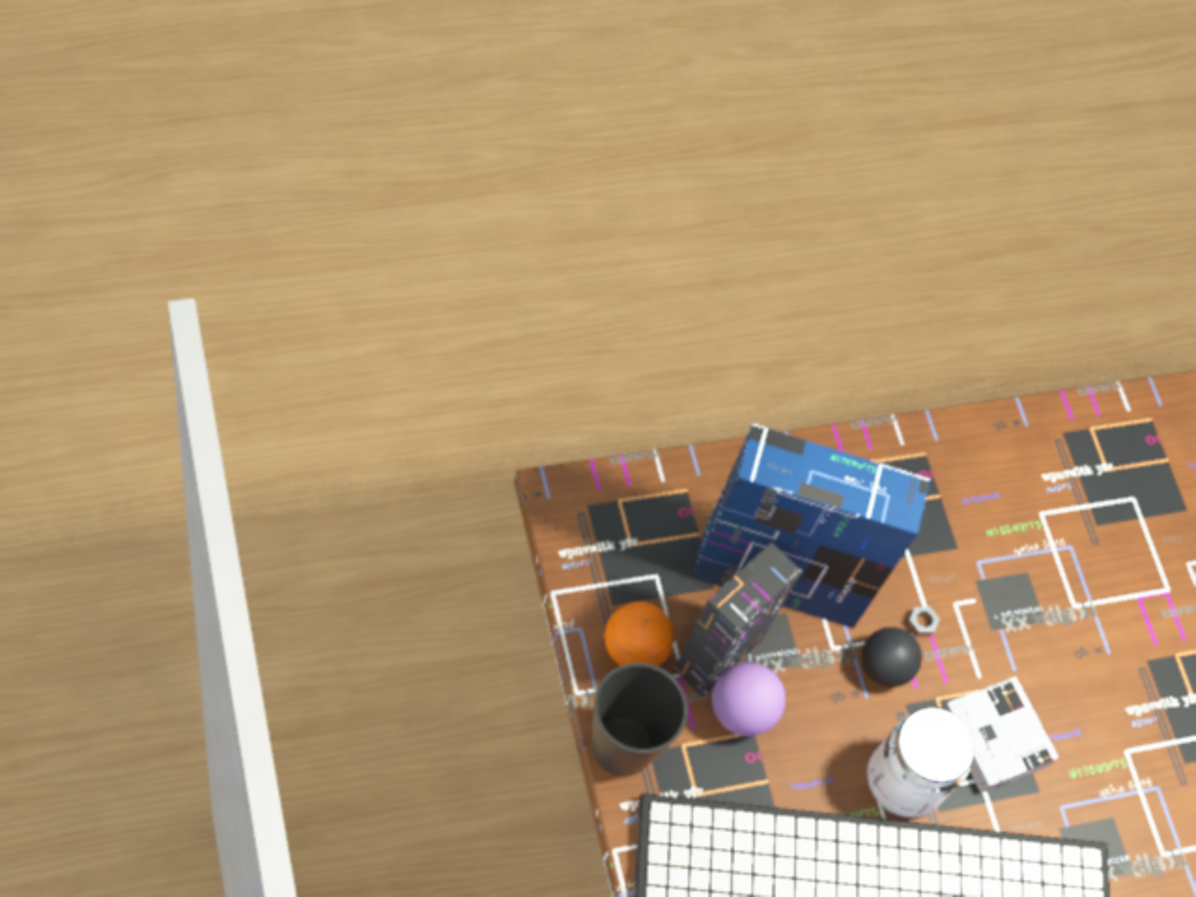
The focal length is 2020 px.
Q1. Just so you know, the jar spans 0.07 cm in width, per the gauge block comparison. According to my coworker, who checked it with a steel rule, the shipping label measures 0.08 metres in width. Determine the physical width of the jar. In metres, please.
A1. 0.07 cm can't be right. It looks like about 0.07 metres.

